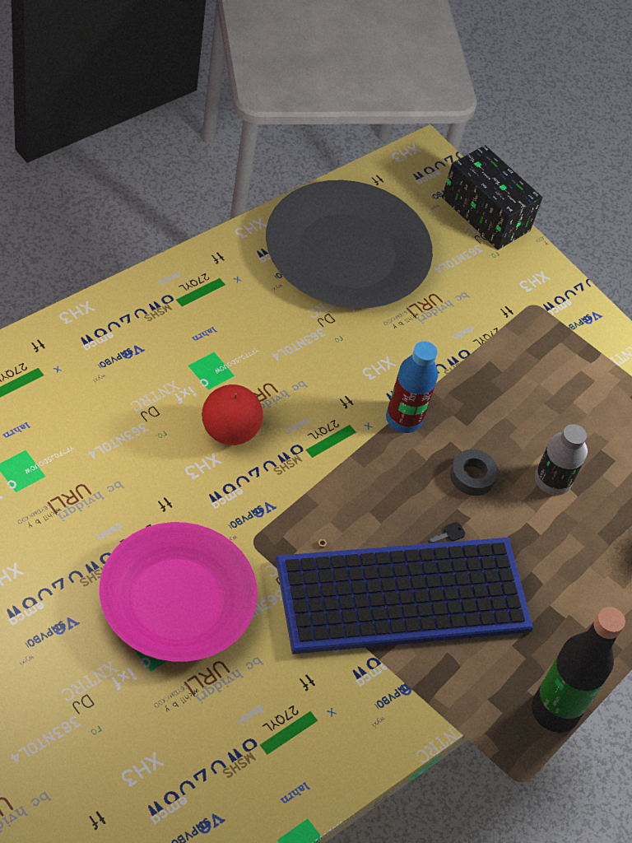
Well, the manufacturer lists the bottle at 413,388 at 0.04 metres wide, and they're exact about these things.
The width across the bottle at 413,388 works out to 0.04 metres.
